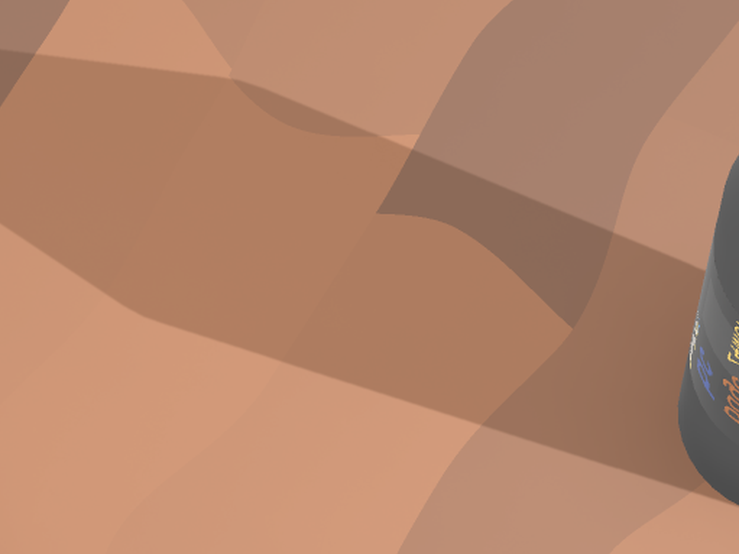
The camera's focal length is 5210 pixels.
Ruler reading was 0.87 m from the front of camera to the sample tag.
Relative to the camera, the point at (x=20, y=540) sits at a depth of 1.4 m.
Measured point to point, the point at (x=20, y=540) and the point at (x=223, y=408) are 0.07 m apart.
